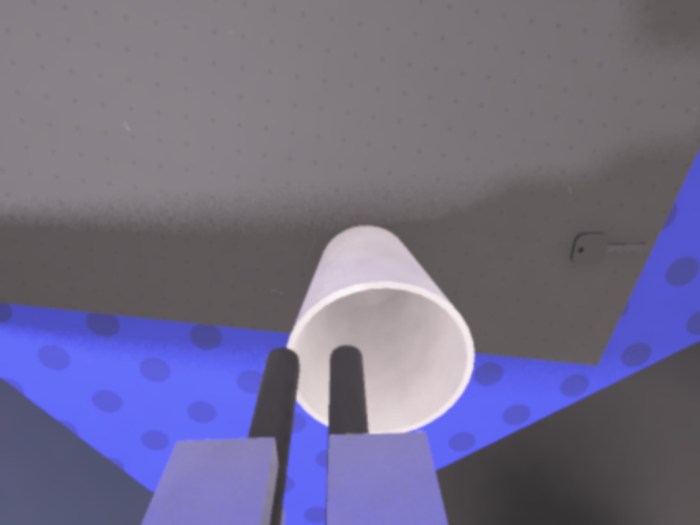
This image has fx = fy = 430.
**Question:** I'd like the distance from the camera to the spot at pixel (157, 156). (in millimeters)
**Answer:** 261

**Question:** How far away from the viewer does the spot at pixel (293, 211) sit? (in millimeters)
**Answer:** 278

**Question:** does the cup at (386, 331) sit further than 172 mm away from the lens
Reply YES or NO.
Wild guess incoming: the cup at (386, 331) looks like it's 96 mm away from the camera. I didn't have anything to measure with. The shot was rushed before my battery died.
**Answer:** YES.

